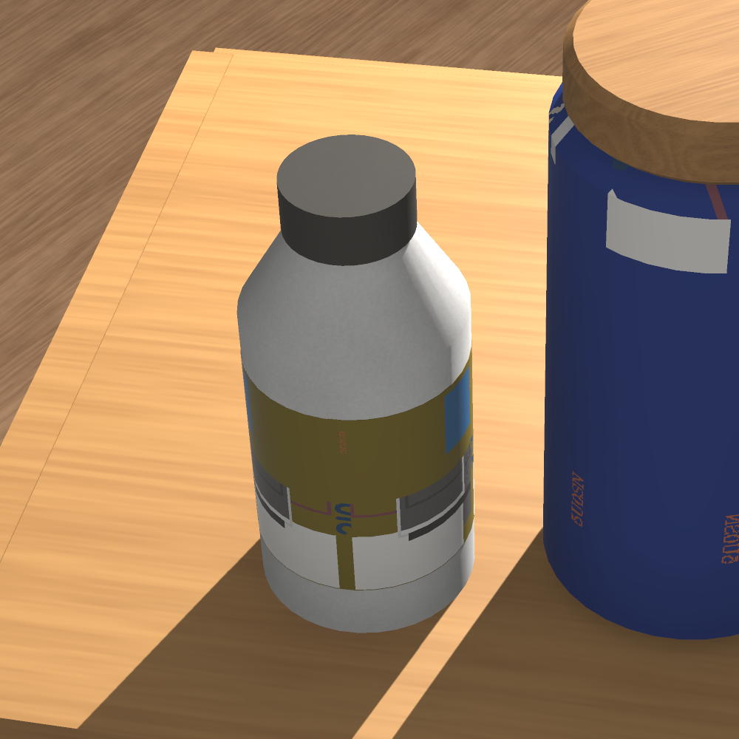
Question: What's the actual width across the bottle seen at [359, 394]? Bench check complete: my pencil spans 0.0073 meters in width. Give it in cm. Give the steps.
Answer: Distance ≈ 50.9 cm
Endpoints: (244, 387), (471, 380)
Size in pixels = sqrt((471 - 244)^2 + (387 - 380)^2) = 227 px
Focal length ≈ 2240 px
Actual size = distance * size in pixels / focal length = 50.9 * 227 / 2240 = 5.2 cm
